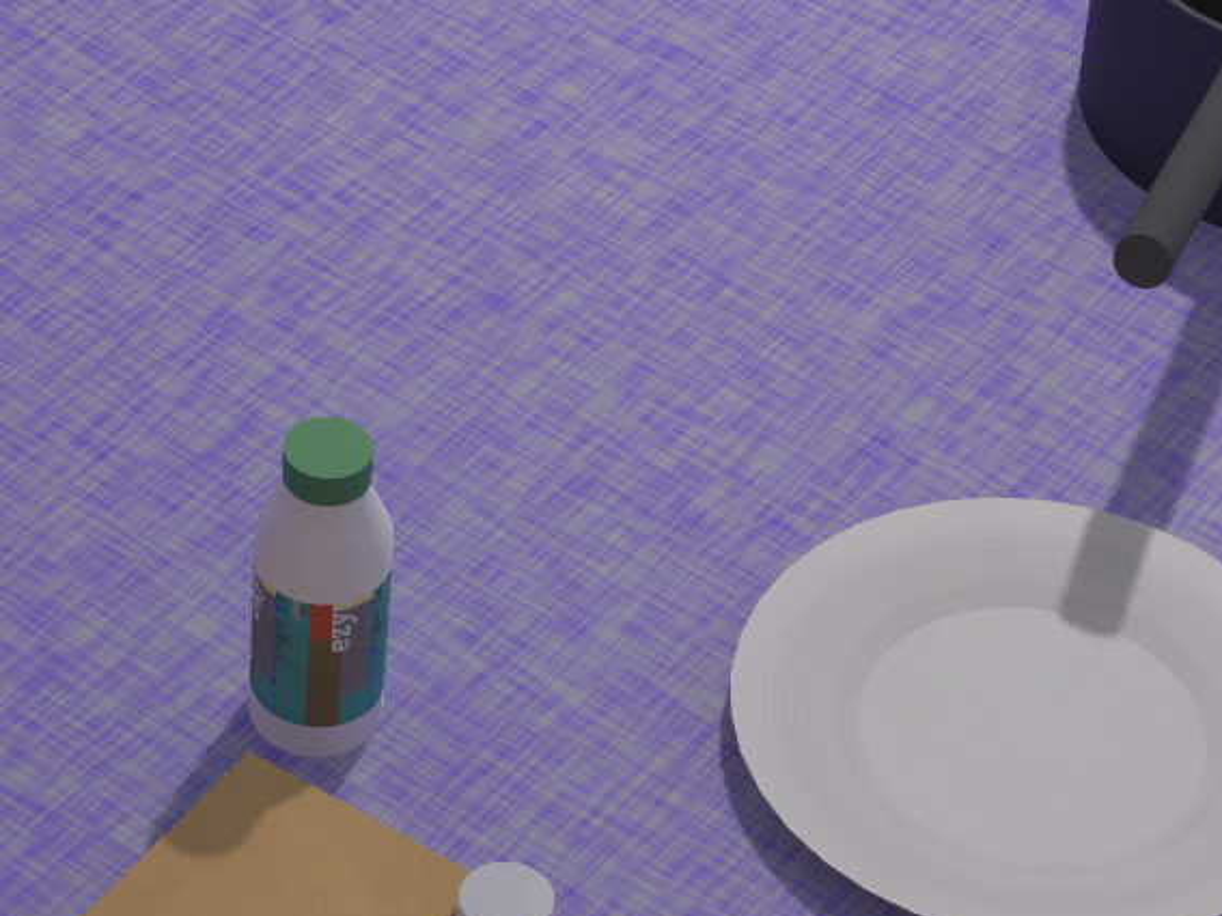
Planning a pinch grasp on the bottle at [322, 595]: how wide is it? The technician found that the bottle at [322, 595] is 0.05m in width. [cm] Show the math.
Physical size: about 5.0 cm (your figure)
No estimate is needed, so the answer is 5.0 cm.
